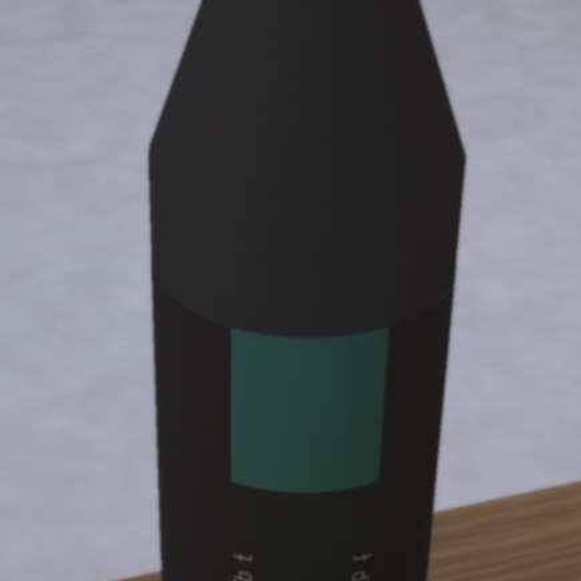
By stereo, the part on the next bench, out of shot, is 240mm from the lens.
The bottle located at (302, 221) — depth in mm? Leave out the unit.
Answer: 264
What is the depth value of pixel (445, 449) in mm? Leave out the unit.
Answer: 1653
